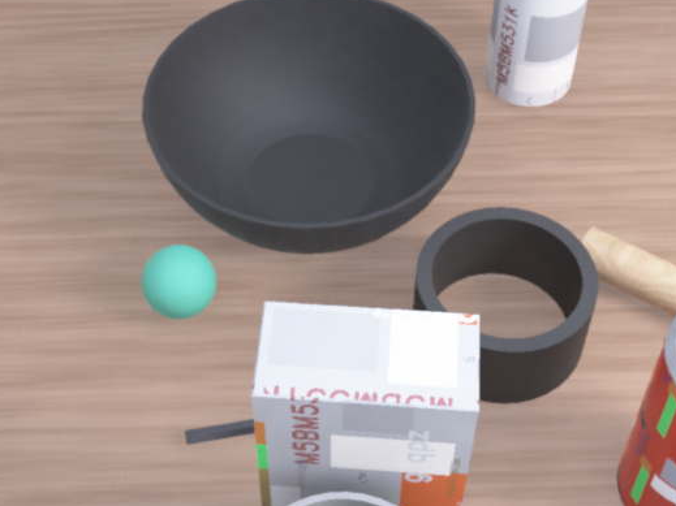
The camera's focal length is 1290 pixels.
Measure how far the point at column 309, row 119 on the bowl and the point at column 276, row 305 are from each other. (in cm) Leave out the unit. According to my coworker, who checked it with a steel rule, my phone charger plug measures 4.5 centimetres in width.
30
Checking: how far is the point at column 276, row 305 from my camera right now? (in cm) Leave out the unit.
49.9
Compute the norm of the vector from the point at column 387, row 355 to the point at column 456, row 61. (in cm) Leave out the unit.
28.2
